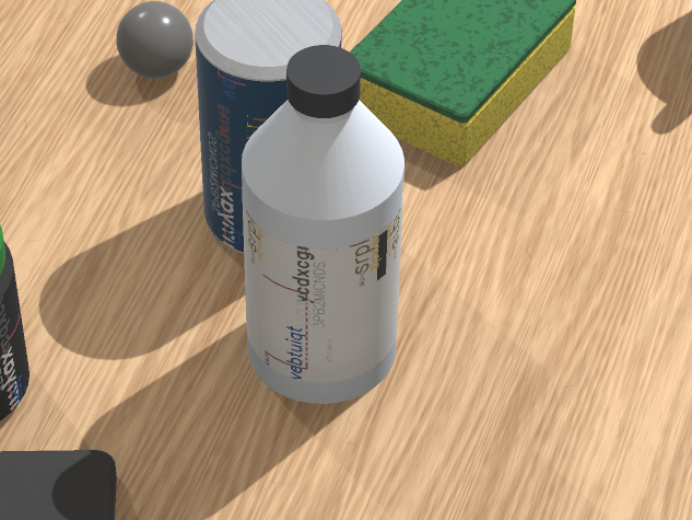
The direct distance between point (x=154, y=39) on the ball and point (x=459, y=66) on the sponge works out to 6.1 inches.
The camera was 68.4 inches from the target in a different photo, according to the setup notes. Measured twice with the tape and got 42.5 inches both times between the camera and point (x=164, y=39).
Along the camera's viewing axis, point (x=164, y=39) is 42.5 inches out.
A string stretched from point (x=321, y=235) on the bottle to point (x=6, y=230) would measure 8.5 inches.
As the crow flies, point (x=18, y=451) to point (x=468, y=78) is 11.7 inches.
